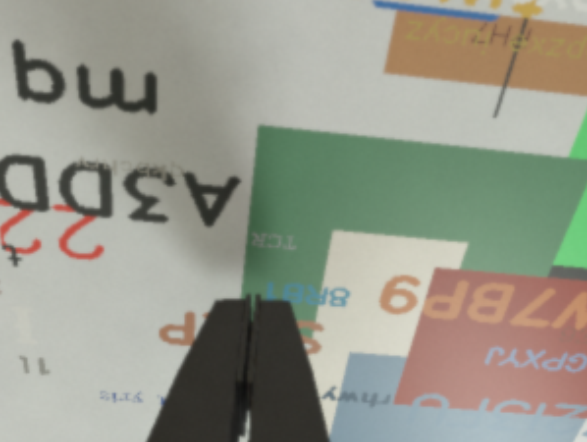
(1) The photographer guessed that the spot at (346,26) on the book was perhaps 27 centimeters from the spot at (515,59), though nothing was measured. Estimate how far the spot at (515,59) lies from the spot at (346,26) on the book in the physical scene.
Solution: ~2.6 centimeters
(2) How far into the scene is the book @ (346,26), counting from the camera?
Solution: The depth is 11.2 centimeters.
